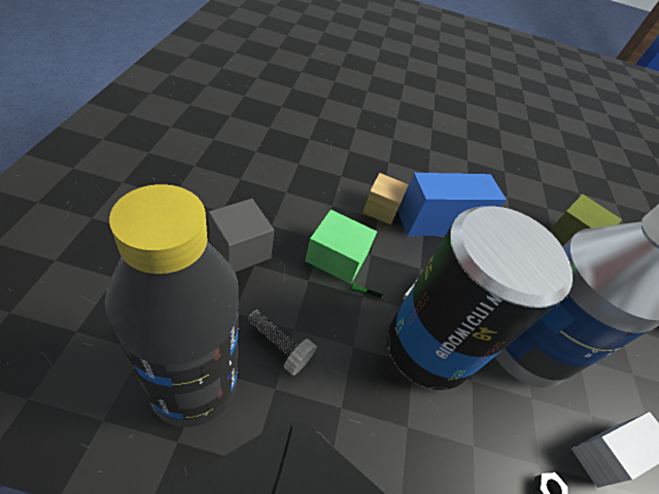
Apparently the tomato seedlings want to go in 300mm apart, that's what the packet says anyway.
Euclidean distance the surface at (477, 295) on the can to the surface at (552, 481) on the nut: 150mm.
